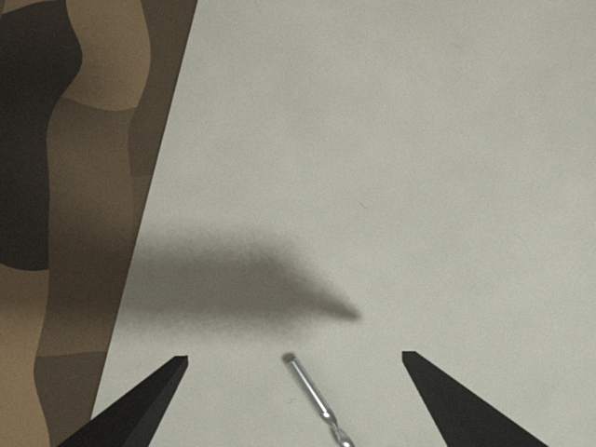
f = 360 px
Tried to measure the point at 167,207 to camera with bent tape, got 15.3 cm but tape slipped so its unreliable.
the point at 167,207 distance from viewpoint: 21.3 cm
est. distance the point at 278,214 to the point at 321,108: 6.7 cm
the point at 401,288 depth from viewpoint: 20 cm
